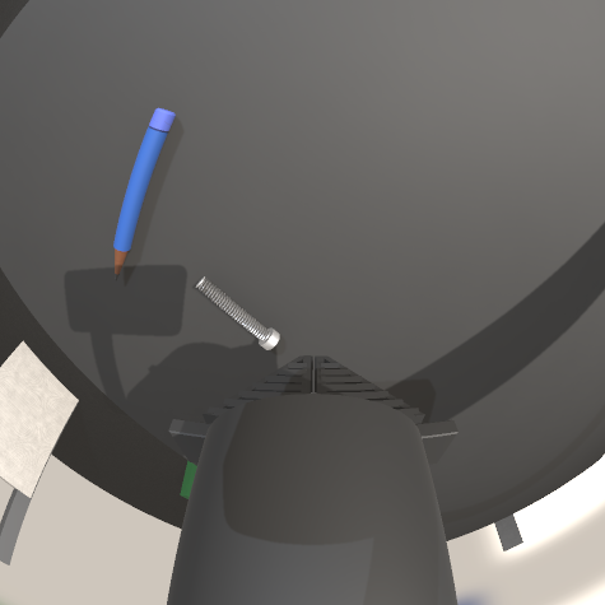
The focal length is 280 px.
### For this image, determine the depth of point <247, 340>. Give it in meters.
0.174 meters, roughly.

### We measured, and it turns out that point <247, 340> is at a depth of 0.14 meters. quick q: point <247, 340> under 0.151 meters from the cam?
Yes

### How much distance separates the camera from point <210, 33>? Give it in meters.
The depth is 0.068 meters.

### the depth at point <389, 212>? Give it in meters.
The depth is 0.107 meters.

